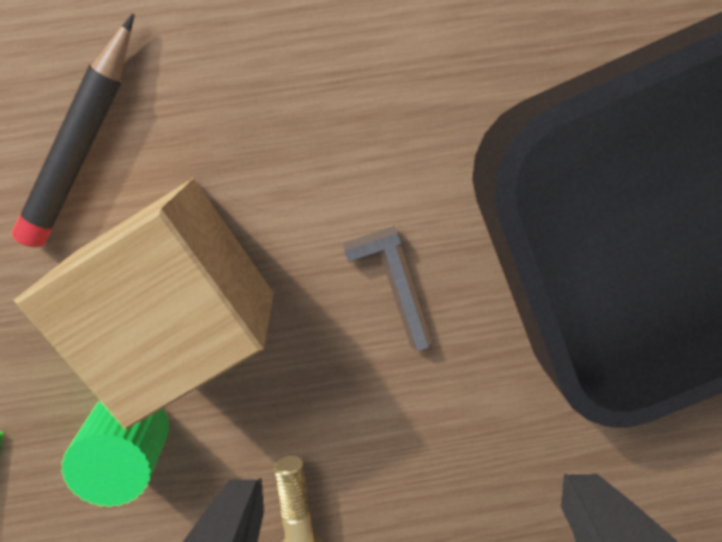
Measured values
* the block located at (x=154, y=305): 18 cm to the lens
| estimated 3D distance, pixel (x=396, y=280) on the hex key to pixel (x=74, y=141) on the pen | 12.1 cm |
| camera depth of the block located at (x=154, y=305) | 18 cm |
